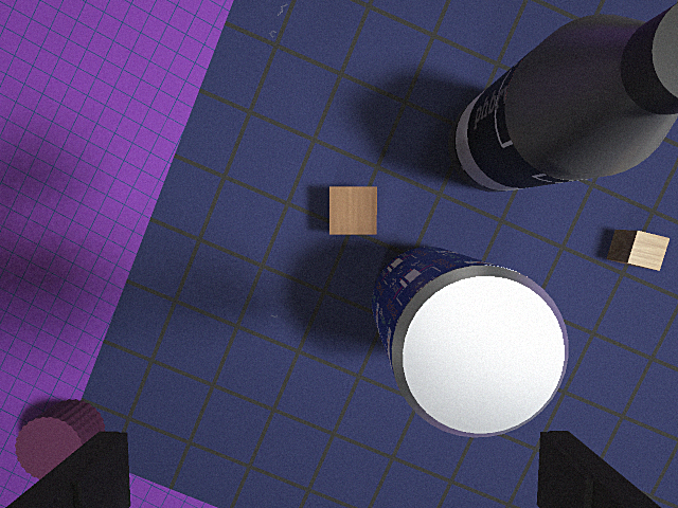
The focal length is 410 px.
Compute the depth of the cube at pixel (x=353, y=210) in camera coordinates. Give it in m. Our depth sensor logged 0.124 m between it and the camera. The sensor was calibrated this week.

0.124 m

